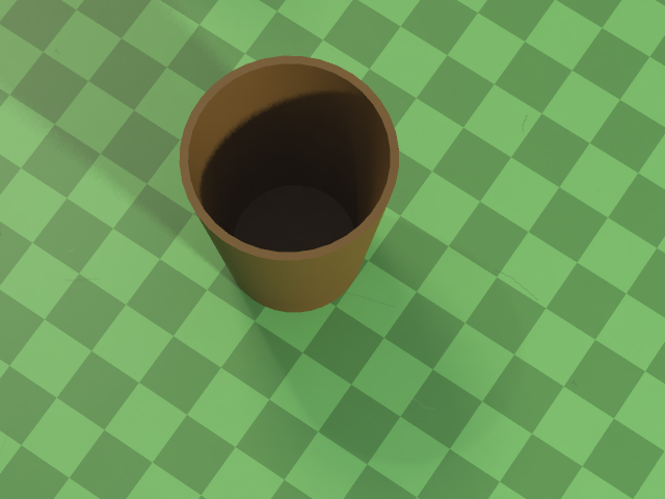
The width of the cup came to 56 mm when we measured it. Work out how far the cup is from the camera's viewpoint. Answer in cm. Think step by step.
Actual size = 5.6 cm (given)
Edge pixels: (206, 230), (392, 122)
Size in the image = √((392 - 206)² + (230 - 122)²) = 215 px
Focal length ≈ 2320 px
Depth = focal length · actual size / size in the image = 2320 · 5.6 / 215 = 60.4 cm
